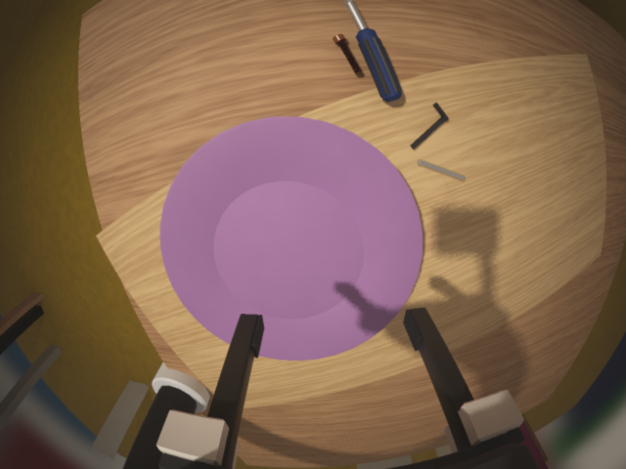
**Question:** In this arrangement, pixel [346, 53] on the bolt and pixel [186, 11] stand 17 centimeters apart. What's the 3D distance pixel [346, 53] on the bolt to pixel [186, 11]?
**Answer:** 17 centimeters.

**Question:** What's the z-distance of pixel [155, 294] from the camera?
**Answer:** 27.3 centimeters.

